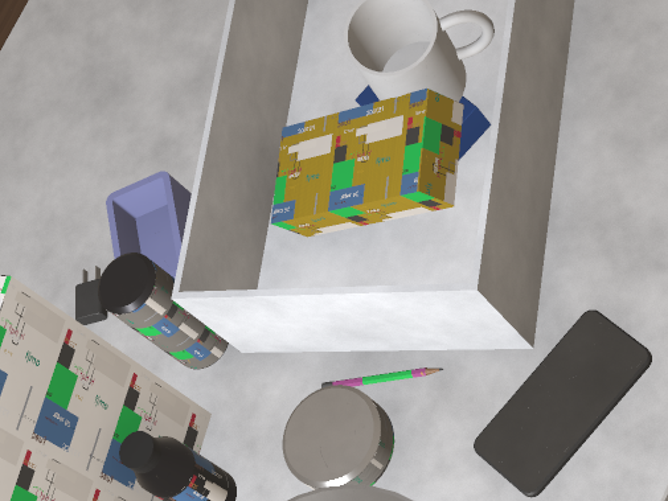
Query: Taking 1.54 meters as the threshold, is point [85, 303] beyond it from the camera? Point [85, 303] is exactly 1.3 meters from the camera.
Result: no
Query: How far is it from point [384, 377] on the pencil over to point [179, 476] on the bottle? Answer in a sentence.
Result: Measured in 3D, the distance from point [384, 377] on the pencil to point [179, 476] on the bottle is 0.14 meters.
